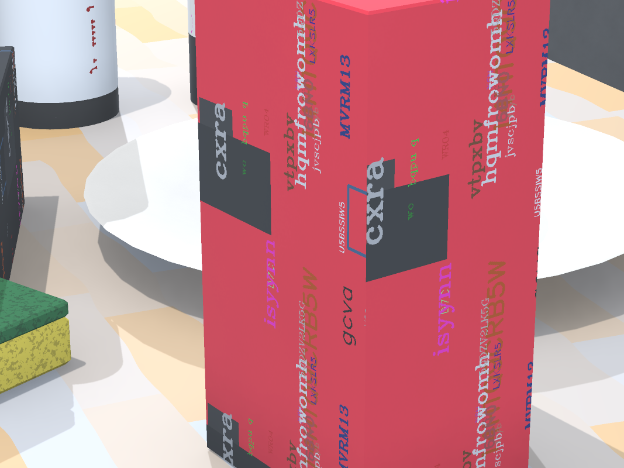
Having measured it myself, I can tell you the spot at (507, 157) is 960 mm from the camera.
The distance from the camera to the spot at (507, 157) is 960 mm.
